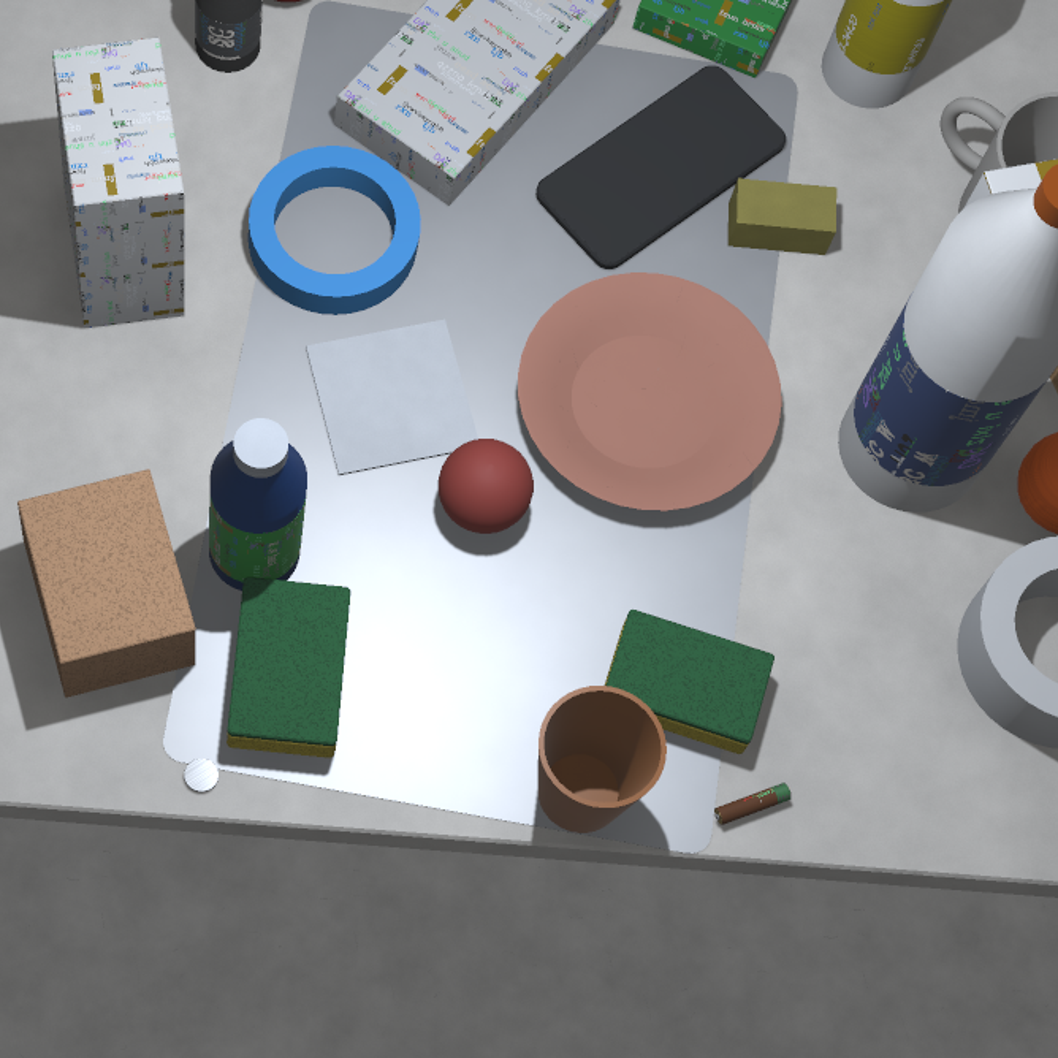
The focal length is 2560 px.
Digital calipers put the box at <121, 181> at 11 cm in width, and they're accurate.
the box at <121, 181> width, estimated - 11 cm
